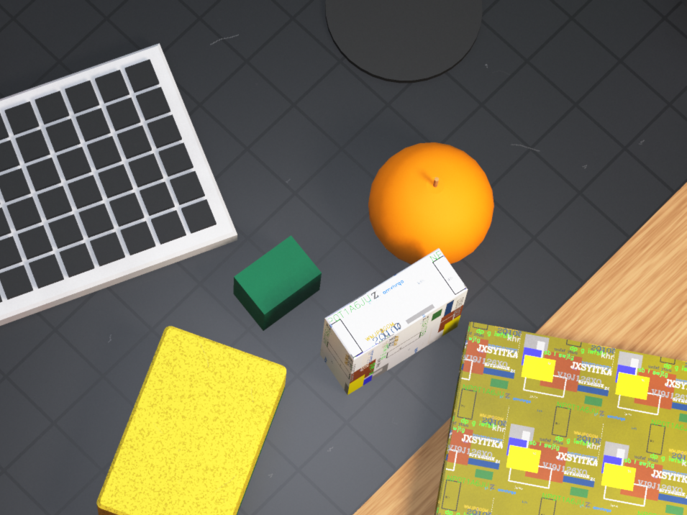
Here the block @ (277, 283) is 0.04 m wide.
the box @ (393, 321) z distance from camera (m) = 1.38
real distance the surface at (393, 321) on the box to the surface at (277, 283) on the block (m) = 0.07
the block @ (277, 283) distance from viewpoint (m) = 1.42
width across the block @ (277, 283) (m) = 0.04
